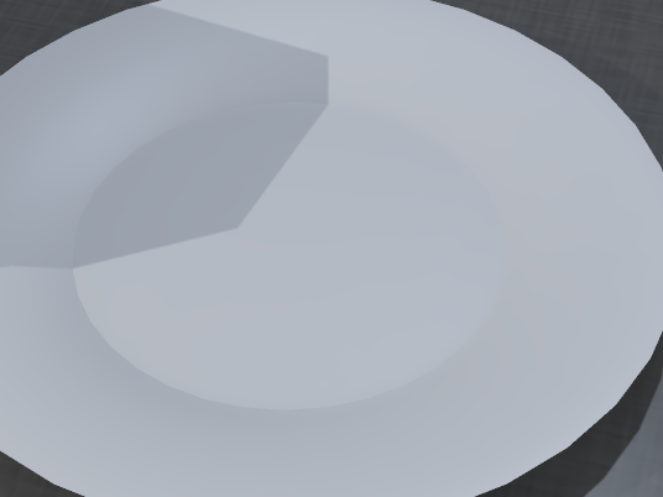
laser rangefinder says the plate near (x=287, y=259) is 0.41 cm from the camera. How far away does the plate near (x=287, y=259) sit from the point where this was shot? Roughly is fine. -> I think there's been a mix-up: it looks like 0.41 m, not 0.41 cm.
